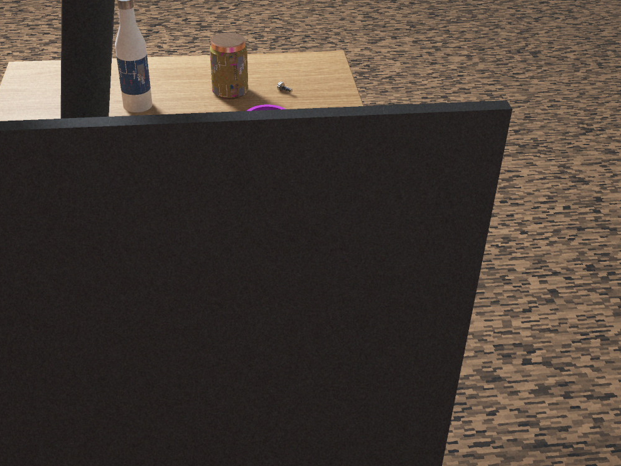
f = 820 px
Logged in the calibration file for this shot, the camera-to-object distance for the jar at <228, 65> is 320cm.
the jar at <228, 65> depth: 320cm
